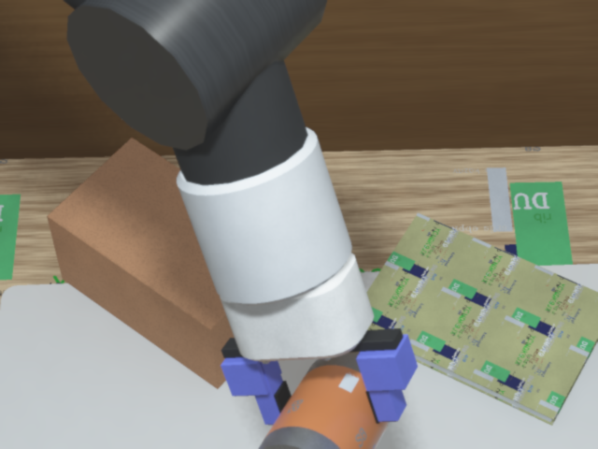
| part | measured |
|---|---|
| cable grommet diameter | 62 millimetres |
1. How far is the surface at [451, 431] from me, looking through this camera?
1222 millimetres
